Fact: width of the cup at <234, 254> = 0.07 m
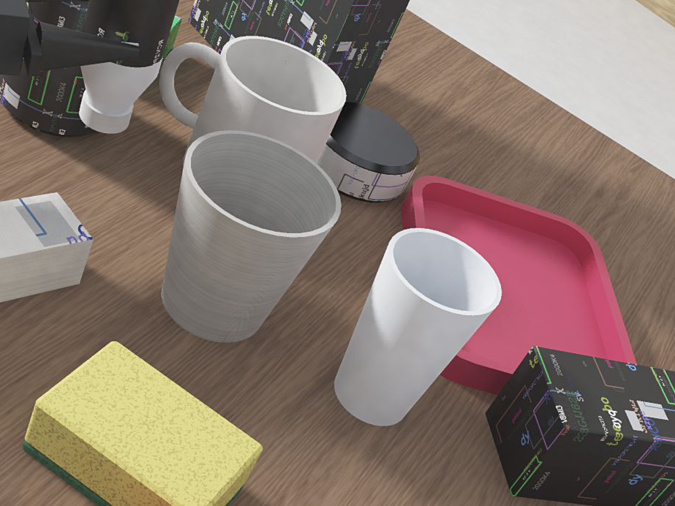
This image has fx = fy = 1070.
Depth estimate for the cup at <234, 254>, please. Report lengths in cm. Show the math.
True size = 7.0 cm (given)
Edge pixels: (172, 226), (313, 251)
Size in the image = √((313 − 172)² + (251 − 226)²) = 143 px
Distance = focal length × true size / size in the image = 1070 × 7.0 / 143 = 52.4 cm
